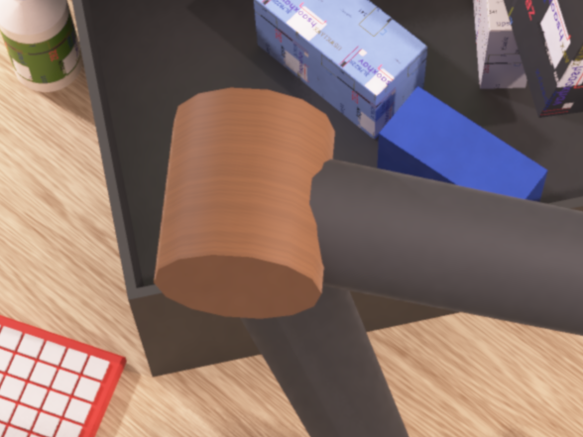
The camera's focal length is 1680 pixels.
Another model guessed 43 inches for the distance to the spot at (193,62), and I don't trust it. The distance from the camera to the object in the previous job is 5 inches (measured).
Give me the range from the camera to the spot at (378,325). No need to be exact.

53 inches

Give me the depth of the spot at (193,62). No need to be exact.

58 inches

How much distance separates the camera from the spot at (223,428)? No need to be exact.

52 inches

